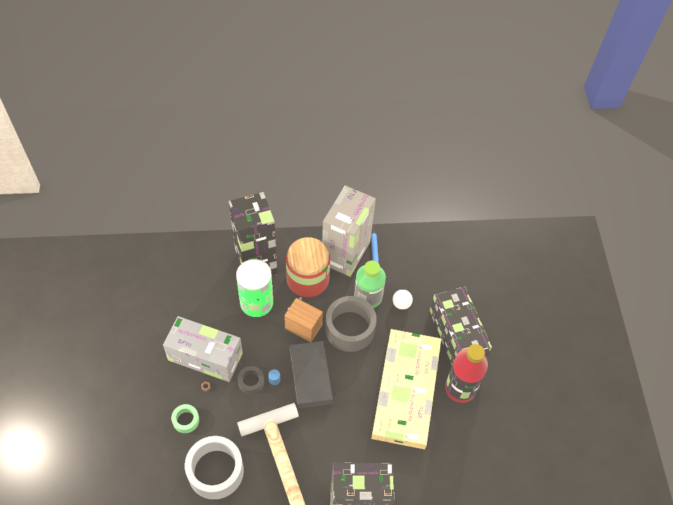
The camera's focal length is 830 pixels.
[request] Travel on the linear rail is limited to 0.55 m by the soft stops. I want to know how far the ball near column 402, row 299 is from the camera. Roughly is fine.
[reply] about 1.6 m
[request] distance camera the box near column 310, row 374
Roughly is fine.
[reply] about 1.6 m
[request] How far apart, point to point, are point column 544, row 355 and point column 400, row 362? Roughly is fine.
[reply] about 0.3 m
